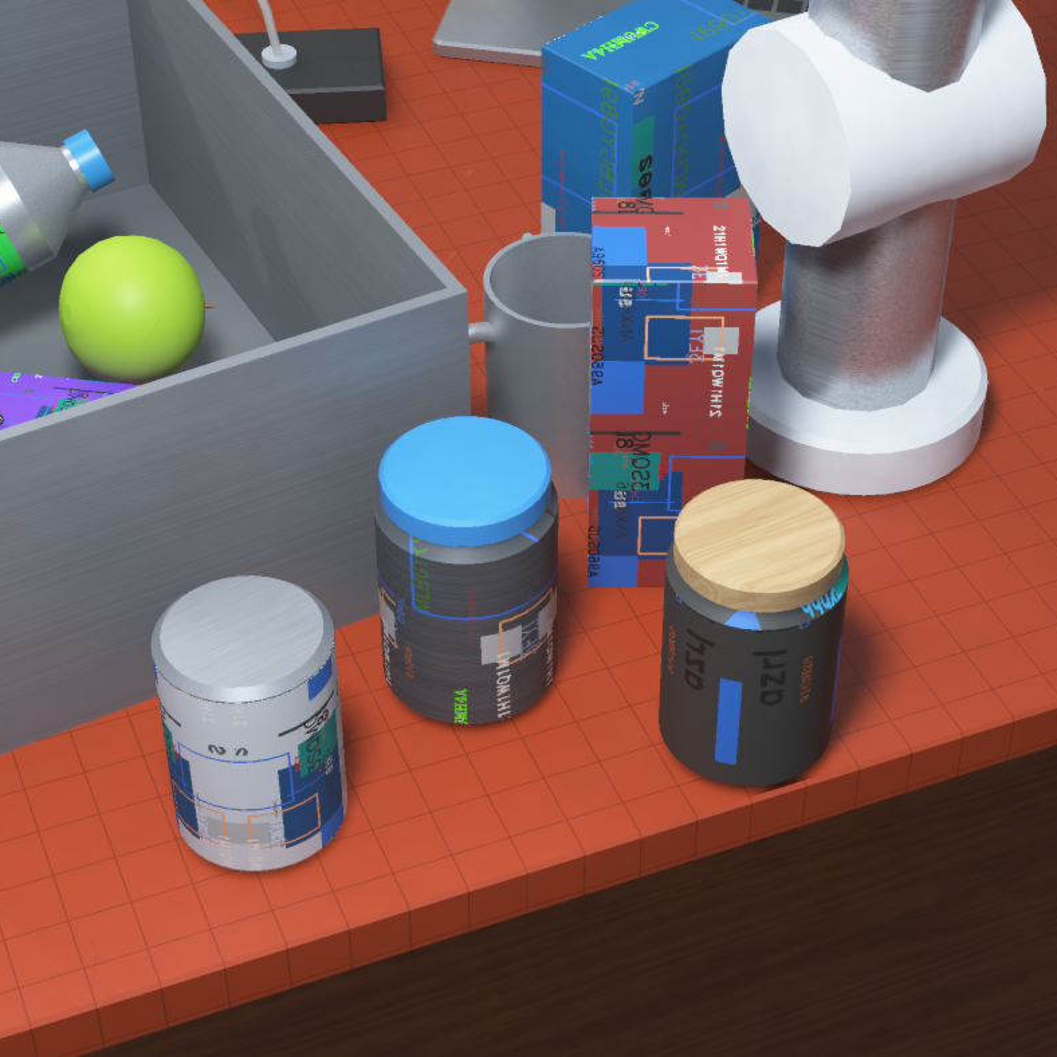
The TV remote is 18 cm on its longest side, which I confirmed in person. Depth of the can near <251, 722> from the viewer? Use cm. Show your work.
Actual span ~ 12.6 cm
Edge pixels: (233, 576), (276, 868)
Span in the image = sqrt((276 - 233)**2 + (868 - 576)**2) = 295 px
Focal length ~ 2420 px
Distance from the camera = focal length * actual span / span in the image = 2420 * 12.6 / 295 = 103.4 cm
